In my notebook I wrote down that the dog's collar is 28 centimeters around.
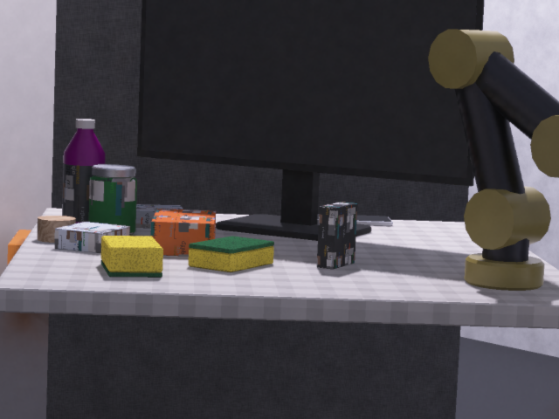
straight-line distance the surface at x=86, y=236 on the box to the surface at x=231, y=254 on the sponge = 24 centimeters
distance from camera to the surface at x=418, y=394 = 298 centimeters
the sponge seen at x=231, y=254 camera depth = 205 centimeters
